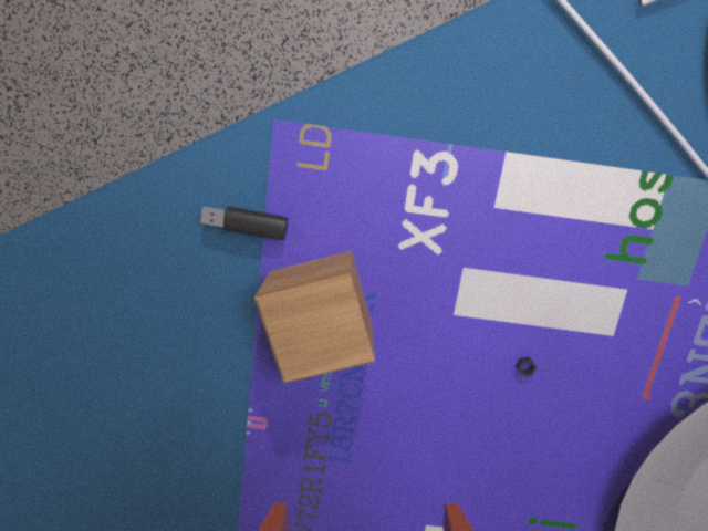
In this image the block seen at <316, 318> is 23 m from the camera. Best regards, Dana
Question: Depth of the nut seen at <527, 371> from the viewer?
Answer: Roughly 28.2 cm

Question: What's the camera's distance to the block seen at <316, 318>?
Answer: That 23 m doesn't fit this picture. I'd estimate 22.8 cm.

